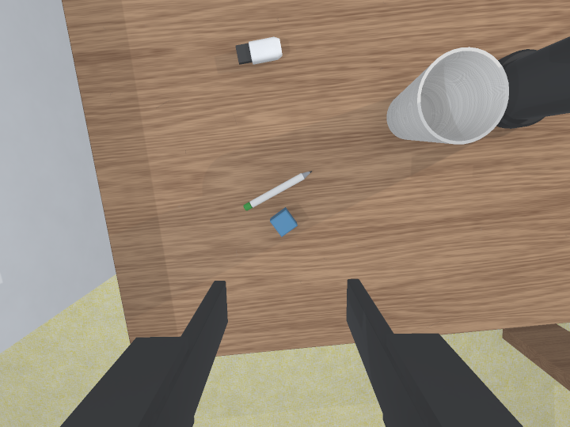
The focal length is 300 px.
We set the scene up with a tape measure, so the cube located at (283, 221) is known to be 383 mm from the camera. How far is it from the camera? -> 383 mm
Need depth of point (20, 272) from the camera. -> About 582 mm
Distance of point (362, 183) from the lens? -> About 403 mm
